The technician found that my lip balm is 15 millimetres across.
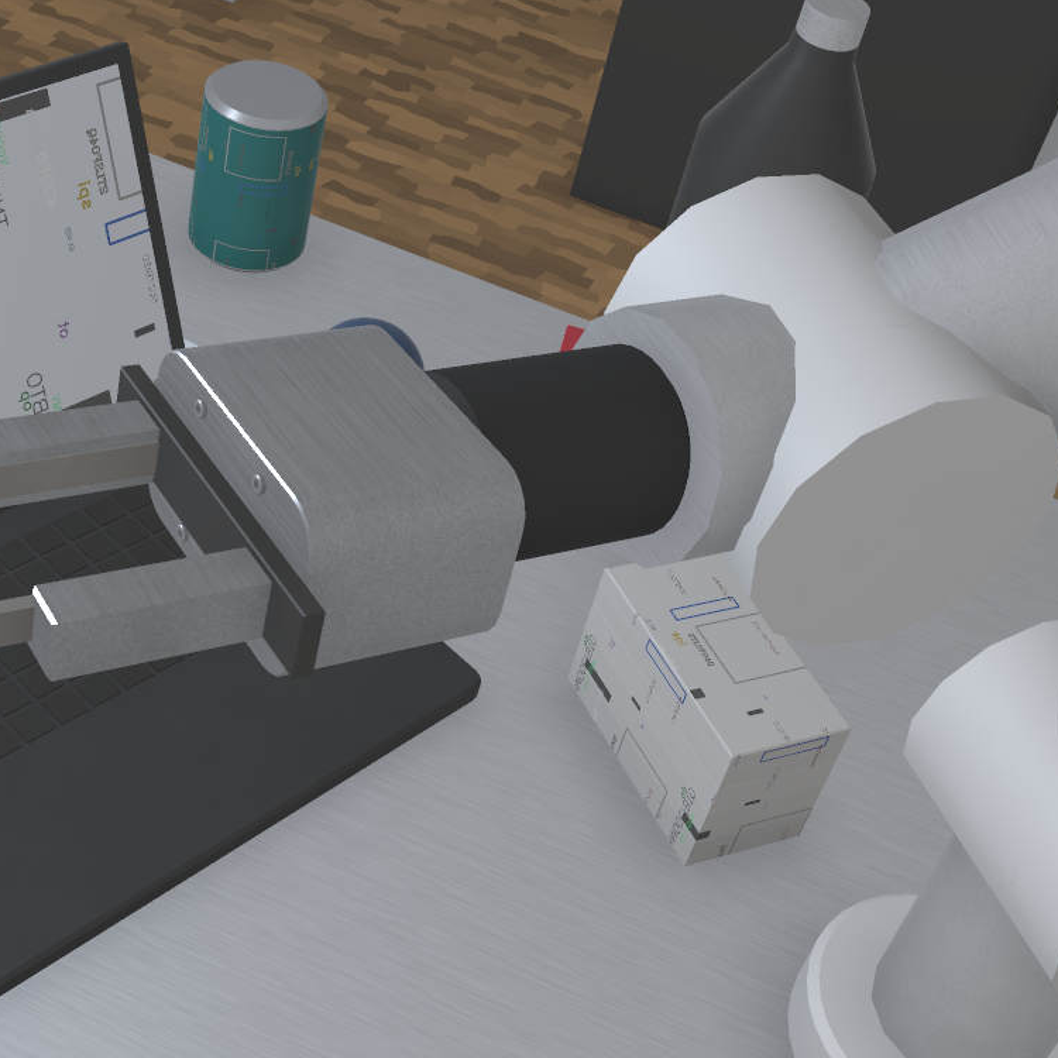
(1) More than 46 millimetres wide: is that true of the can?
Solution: Yes
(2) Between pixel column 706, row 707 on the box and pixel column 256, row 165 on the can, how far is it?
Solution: 448 millimetres
